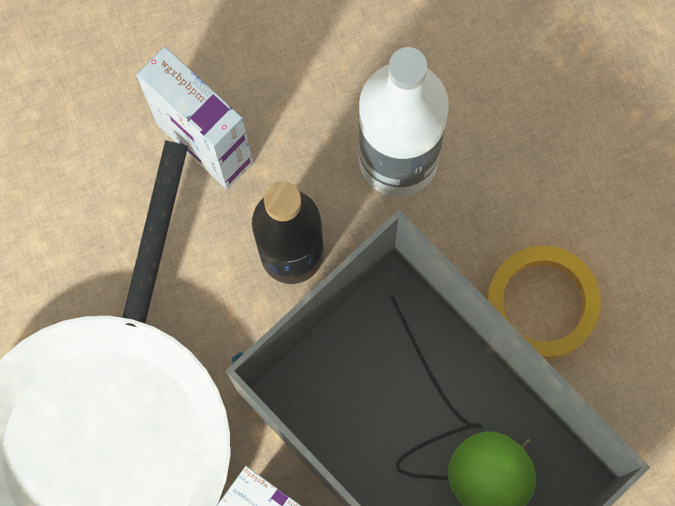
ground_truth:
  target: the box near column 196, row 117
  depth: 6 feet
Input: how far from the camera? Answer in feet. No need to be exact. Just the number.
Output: 6
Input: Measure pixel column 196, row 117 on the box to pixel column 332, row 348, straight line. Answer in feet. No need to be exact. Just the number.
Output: 1
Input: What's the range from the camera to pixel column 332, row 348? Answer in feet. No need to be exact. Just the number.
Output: 7
